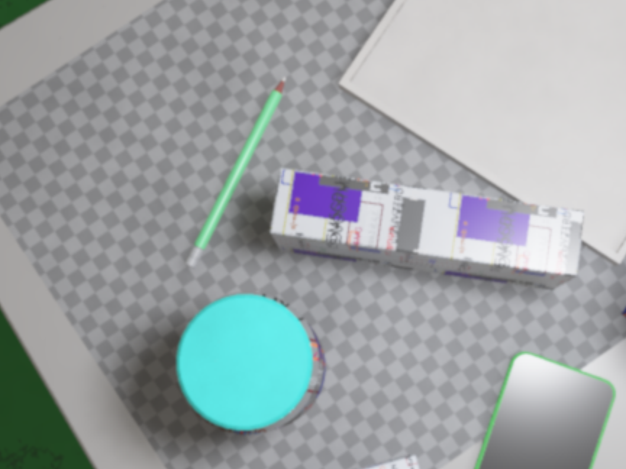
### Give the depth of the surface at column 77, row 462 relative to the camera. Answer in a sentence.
Along the camera's viewing axis, the surface at column 77, row 462 is 1.471 m out.

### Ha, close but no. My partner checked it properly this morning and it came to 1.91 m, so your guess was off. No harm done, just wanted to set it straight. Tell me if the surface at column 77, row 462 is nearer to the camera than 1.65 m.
No

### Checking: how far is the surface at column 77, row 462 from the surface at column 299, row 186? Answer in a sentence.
The segment joining the surface at column 77, row 462 and the surface at column 299, row 186 has a length of 1.25 m.

